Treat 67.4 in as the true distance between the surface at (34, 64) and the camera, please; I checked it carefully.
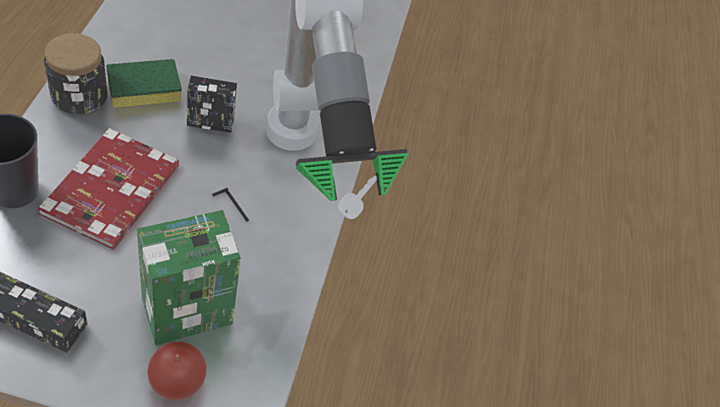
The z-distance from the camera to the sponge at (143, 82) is 35.2 in.
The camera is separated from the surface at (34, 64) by 67.4 in.
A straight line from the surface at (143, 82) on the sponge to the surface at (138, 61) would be 2.4 in long.
